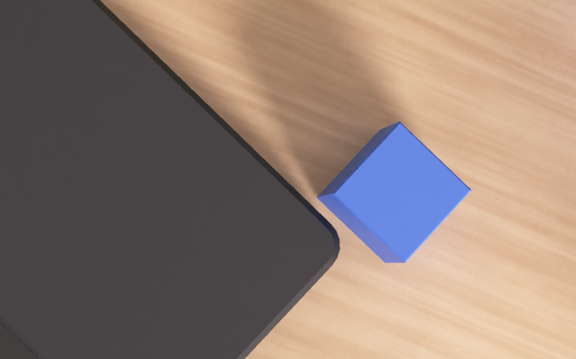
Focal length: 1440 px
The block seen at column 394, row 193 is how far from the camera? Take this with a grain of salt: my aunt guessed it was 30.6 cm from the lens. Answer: 40.1 cm
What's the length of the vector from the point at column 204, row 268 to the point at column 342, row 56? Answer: 7.7 cm
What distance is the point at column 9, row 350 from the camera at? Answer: 39.7 cm
